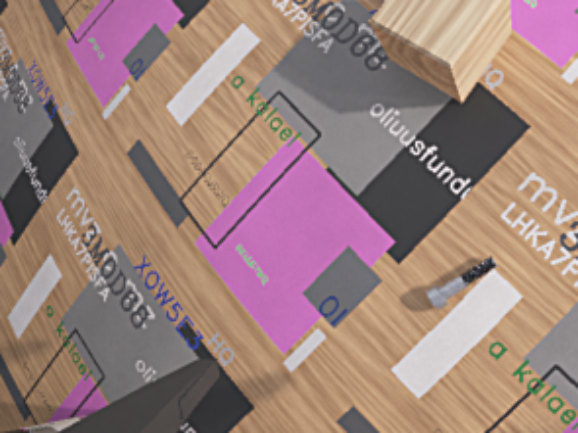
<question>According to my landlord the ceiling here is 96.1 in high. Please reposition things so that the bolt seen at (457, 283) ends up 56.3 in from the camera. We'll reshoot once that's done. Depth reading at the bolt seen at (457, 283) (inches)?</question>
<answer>Somewhere near 7.3 in.</answer>
